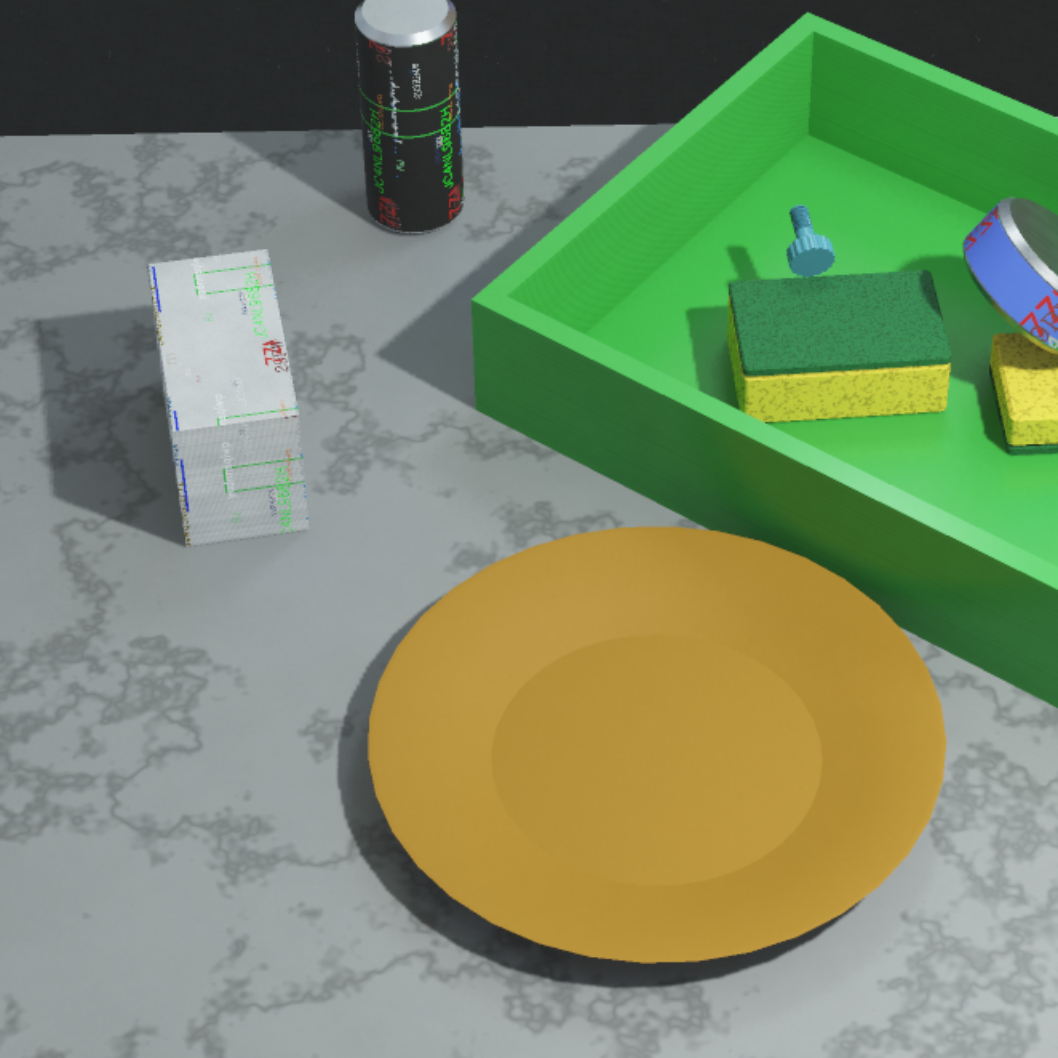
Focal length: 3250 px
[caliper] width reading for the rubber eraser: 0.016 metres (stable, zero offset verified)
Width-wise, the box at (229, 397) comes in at 0.06 metres.
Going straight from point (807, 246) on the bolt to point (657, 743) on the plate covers 0.3 metres.
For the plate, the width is 0.26 metres.
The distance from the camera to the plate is 1.5 metres.
